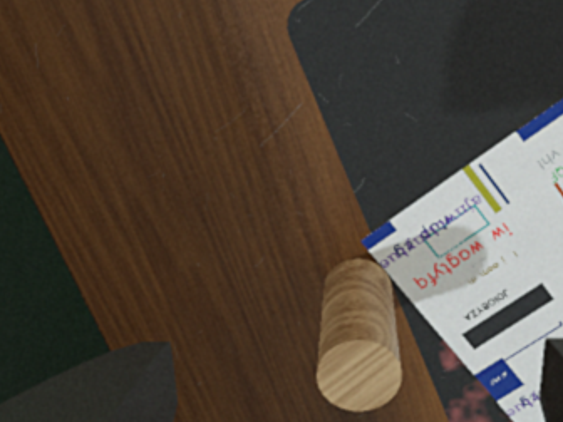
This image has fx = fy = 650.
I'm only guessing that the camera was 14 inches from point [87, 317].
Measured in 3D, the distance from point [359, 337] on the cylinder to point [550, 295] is 4.6 inches.
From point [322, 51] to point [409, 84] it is 1.6 inches.
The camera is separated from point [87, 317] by 29.9 inches.
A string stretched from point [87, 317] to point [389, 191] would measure 21.5 inches.
